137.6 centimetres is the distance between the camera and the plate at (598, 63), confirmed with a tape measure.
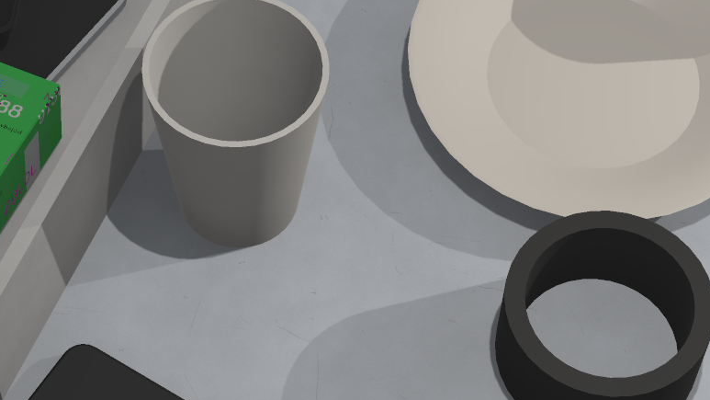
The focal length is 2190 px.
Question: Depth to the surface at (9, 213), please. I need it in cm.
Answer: The depth is 128.9 centimetres.

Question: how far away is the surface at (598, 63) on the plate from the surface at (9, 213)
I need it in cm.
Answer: 37.8 centimetres

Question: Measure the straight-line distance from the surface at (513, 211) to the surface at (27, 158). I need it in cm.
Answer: I get 29.3 centimetres.

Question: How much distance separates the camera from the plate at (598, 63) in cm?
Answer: Using the given value, 137.6 centimetres.

